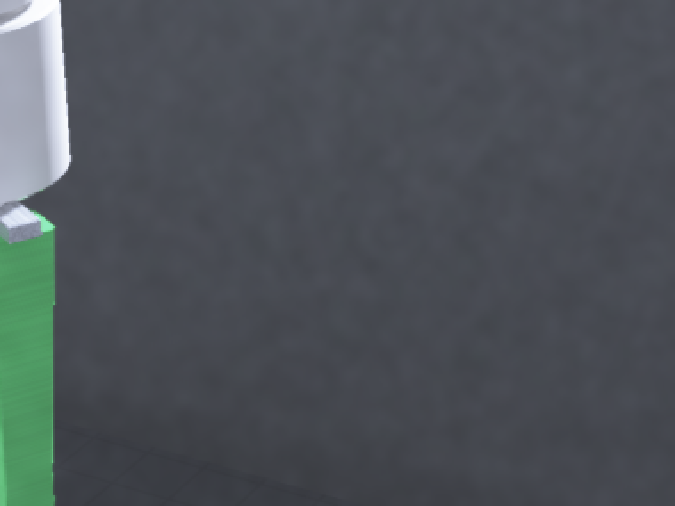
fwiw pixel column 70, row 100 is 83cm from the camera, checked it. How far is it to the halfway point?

41.5cm

